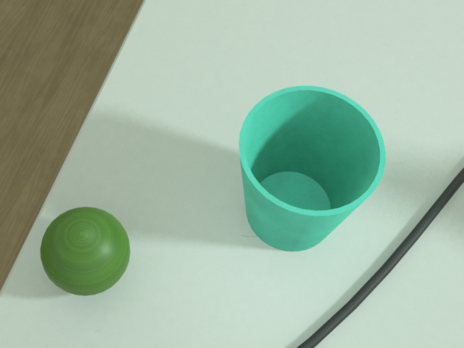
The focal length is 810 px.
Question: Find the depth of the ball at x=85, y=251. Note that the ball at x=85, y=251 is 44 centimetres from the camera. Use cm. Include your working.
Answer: Distance = 44.0 cm (from the question)
So the depth is 44.0 cm.
